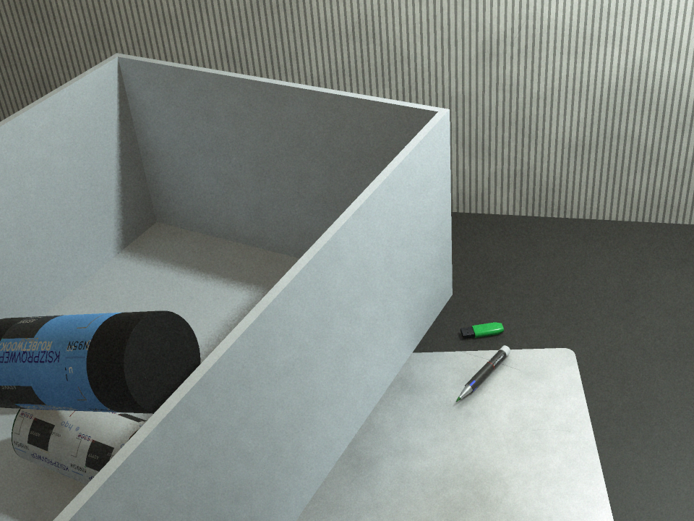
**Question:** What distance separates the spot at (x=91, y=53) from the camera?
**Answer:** roughly 47.8 inches

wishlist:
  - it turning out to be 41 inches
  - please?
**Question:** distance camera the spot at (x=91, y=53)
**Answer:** roughly 47.8 inches

